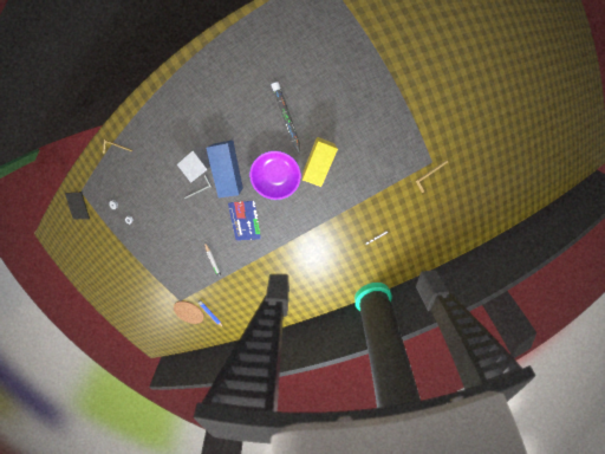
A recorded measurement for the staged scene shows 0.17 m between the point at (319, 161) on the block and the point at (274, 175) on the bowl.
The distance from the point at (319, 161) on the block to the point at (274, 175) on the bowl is 0.17 m.
